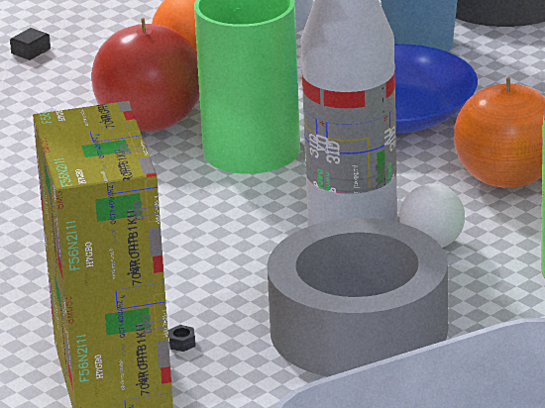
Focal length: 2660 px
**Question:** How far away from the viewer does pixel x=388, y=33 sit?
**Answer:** ~1.69 m.

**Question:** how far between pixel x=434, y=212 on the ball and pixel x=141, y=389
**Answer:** ~0.25 m.

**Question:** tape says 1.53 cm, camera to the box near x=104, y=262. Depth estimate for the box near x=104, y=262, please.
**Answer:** That 1.53 cm doesn't fit this picture. I'd estimate 1.53 m.

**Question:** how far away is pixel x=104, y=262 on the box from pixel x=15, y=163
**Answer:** ~0.35 m.

